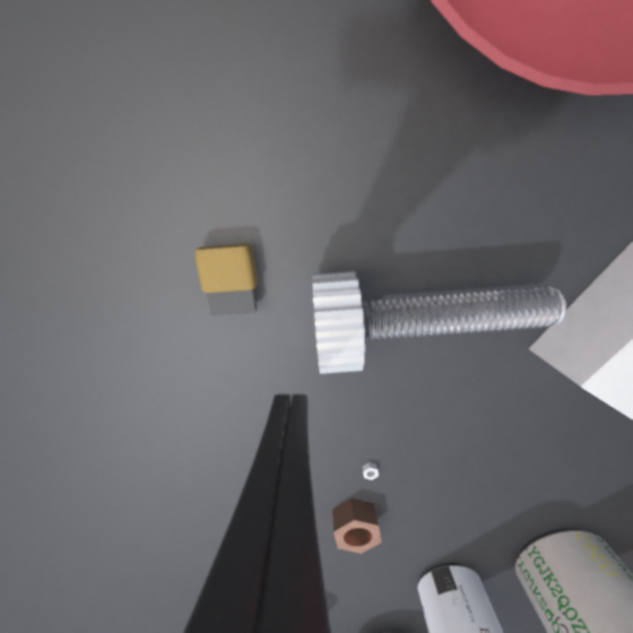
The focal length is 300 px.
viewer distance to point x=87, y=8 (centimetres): 12.1
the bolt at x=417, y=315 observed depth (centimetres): 14
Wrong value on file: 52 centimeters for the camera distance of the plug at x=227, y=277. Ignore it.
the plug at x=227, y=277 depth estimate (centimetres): 15
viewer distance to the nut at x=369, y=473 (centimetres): 21.6
